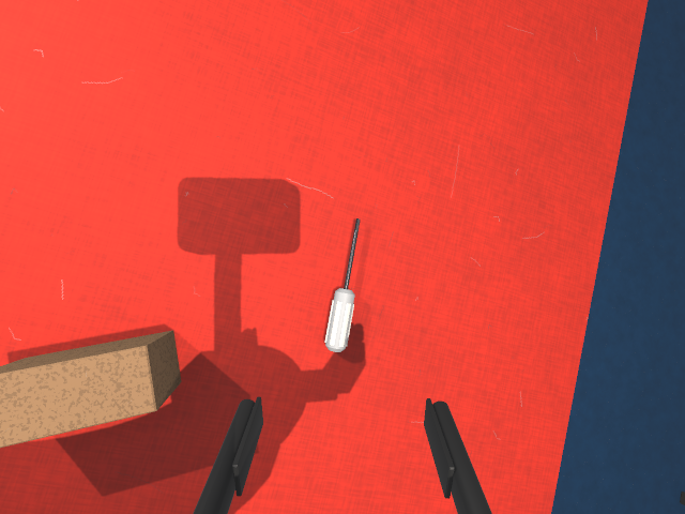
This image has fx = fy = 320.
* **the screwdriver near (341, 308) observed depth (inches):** 9.4
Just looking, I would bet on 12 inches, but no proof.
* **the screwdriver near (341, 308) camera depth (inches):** 9.4
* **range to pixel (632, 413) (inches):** 56.4
